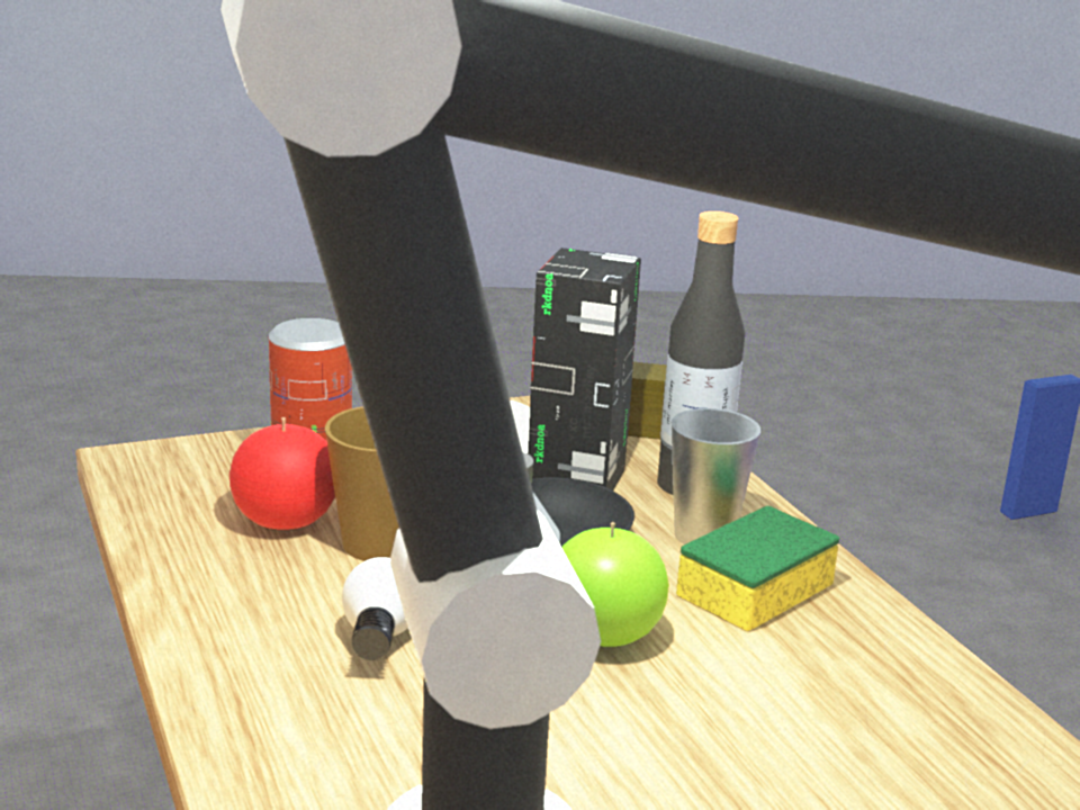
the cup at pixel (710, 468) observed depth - 1095 mm
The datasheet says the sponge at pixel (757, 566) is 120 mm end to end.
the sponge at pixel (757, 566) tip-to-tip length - 120 mm
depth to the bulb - 973 mm
